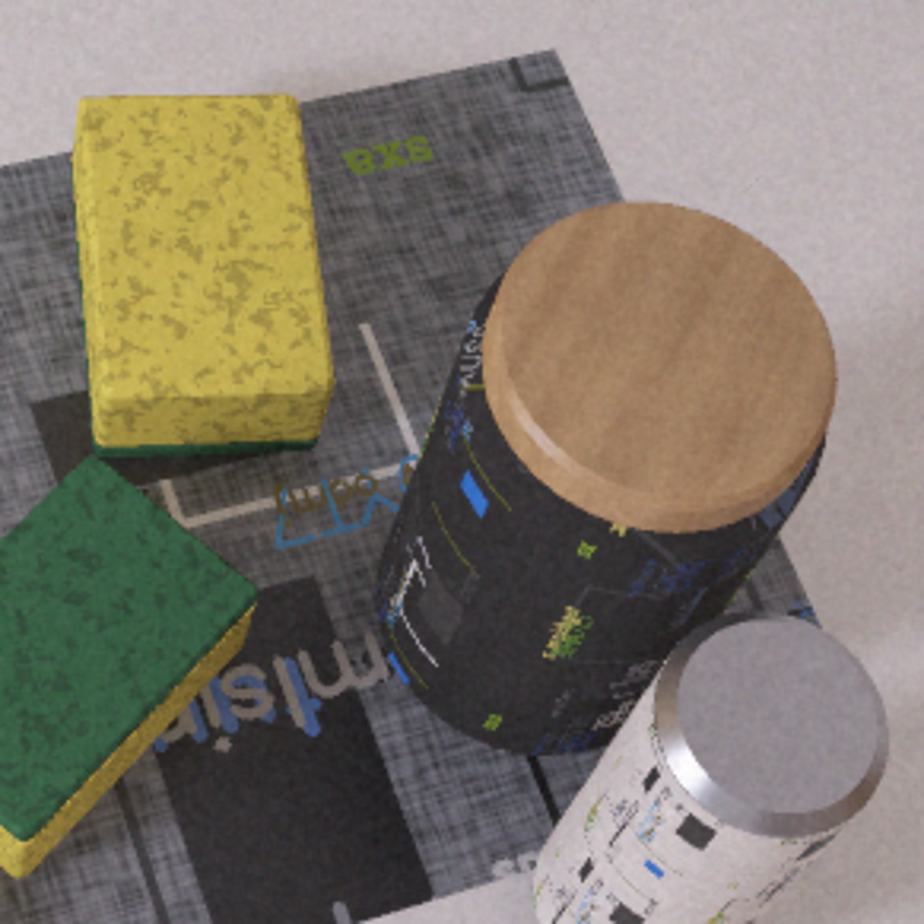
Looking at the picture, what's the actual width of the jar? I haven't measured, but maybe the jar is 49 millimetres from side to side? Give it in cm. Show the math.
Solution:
Depth ≈ 61.3 cm
Endpoints: (448, 378), (747, 577)
Apparent size = sqrt((747 - 448)^2 + (577 - 378)^2) = 359 px
Focal length ≈ 2640 px
Real size = depth * apparent size / focal length = 61.3 * 359 / 2640 = 8.3 cm
